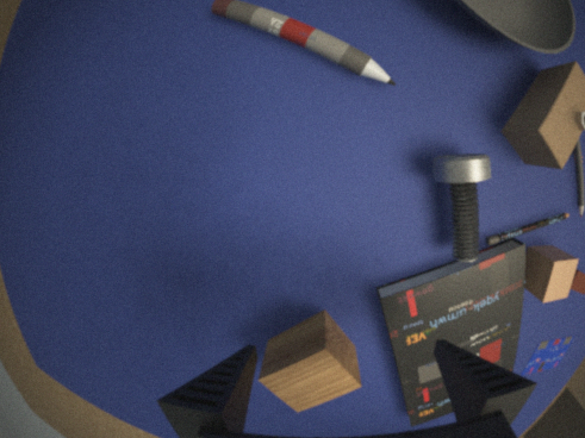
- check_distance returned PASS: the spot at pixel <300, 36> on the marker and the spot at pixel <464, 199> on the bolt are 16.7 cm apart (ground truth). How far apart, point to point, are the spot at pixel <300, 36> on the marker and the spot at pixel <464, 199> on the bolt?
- 16.7 cm.
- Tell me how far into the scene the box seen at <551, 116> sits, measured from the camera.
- Approximately 11.8 cm.
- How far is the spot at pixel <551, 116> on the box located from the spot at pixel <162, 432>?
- Approximately 66.2 cm.
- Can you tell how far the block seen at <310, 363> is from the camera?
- Approximately 17.9 cm.
